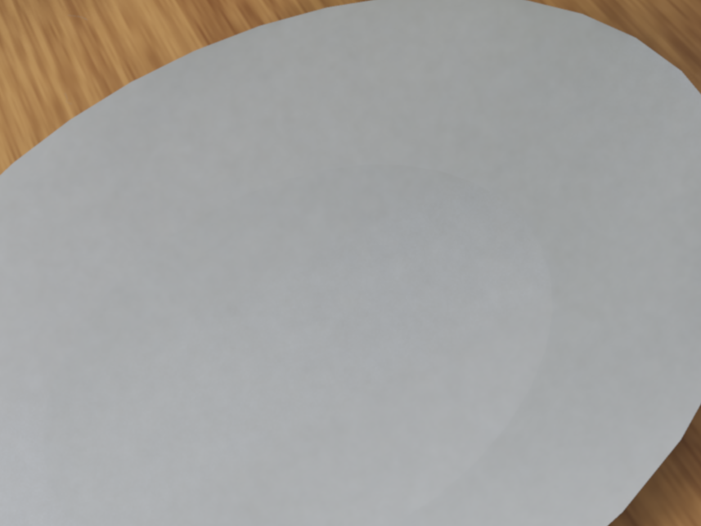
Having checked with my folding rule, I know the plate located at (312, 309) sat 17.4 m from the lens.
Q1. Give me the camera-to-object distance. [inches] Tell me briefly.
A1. I think there's been a mix-up: it looks like 17.4 in, not 17.4 m.

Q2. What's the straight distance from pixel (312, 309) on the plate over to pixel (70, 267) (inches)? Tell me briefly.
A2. They're about 2.7 in apart.

